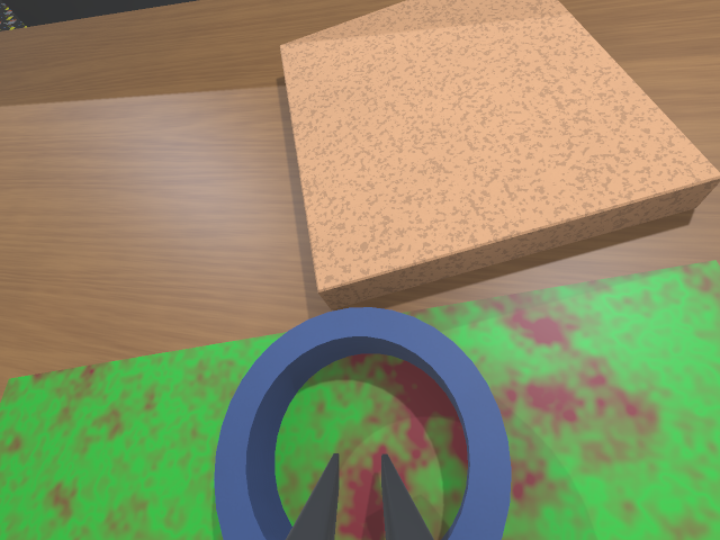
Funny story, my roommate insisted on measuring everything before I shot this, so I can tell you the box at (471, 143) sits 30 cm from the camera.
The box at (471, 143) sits 30 cm from the camera.
